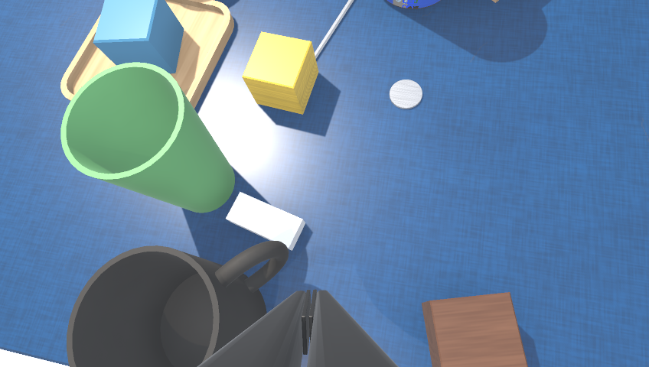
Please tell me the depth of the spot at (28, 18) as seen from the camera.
Somewhere near 39.2 centimeters.
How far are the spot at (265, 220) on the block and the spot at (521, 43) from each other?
My estimate is 24.3 centimeters.
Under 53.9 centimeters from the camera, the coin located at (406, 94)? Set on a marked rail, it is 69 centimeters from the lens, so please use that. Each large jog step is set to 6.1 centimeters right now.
no
